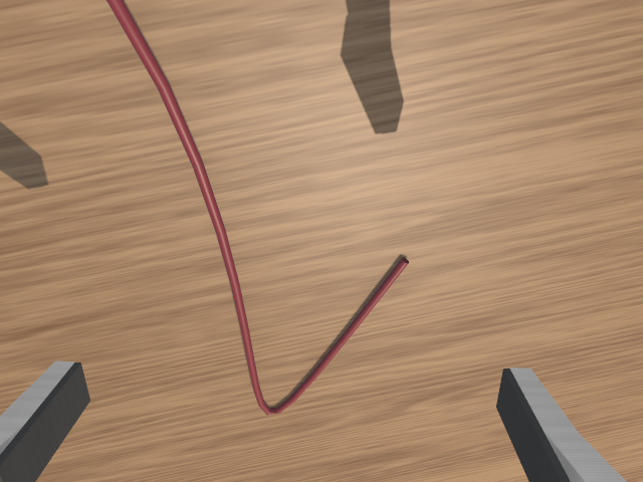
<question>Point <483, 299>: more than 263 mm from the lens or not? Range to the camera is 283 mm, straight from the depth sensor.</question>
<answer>yes</answer>
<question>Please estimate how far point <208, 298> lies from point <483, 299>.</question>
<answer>I get 163 mm.</answer>
